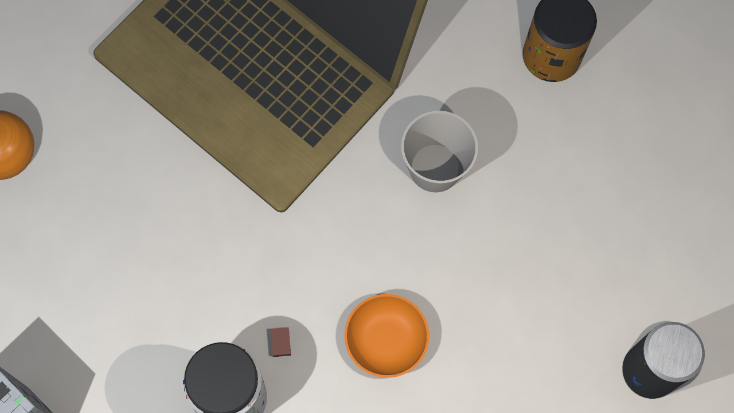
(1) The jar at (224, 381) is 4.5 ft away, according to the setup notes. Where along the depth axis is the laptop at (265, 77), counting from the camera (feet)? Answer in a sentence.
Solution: The range from the camera to the laptop at (265, 77) is 5.3 ft.
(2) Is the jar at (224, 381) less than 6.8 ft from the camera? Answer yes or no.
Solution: Yes.
